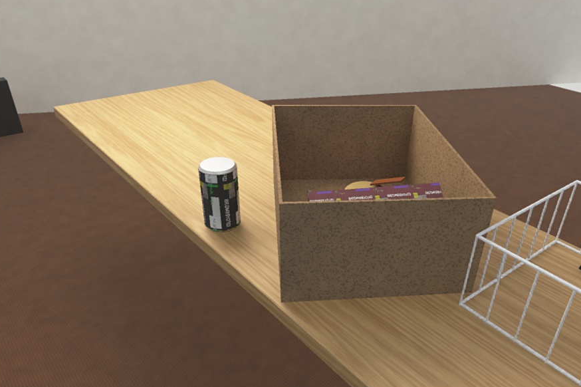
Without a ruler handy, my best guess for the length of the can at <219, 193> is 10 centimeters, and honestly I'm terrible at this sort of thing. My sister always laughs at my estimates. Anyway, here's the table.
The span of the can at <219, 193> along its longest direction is 13.2 centimeters.
